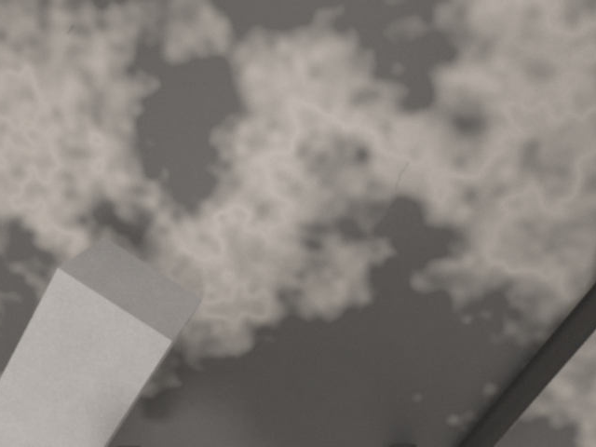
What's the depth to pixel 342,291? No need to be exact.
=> 14 cm
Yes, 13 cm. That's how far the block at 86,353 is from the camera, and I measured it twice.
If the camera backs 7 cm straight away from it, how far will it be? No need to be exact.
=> 20 cm
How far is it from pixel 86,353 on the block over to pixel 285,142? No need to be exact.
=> 7 cm
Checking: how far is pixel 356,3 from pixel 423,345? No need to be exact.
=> 8 cm
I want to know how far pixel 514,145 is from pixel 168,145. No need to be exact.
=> 8 cm
